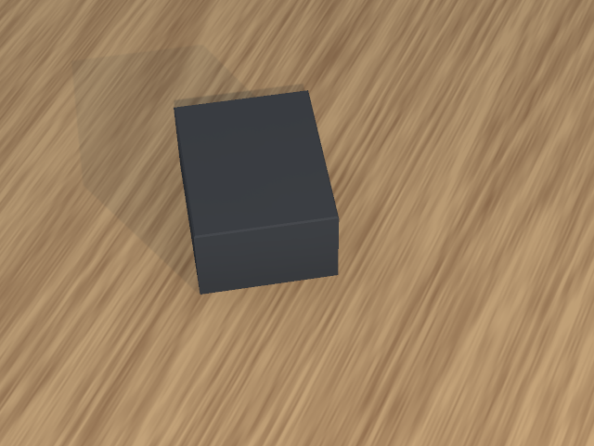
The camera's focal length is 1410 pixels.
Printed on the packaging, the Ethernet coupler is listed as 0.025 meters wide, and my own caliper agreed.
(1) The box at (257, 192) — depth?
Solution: about 0.679 meters
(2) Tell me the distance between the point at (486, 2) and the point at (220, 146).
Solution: about 0.219 meters
